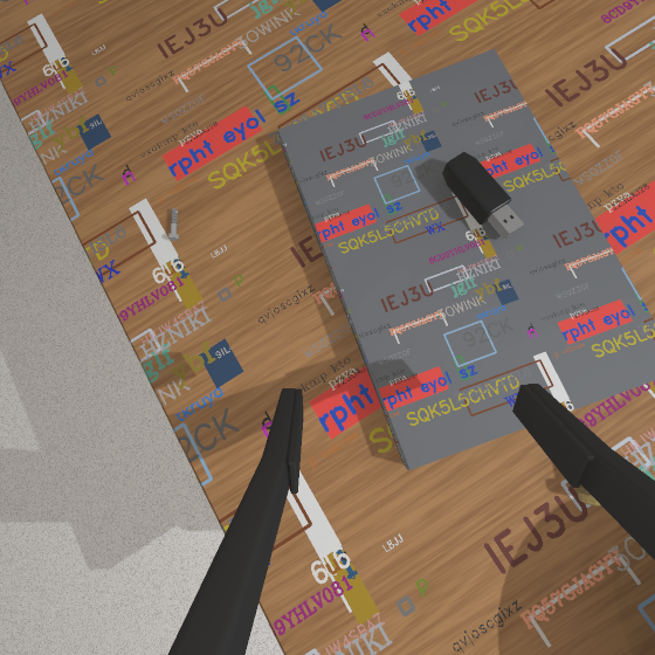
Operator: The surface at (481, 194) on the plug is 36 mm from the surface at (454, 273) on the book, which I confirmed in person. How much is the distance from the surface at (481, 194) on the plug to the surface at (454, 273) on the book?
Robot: 36 mm.
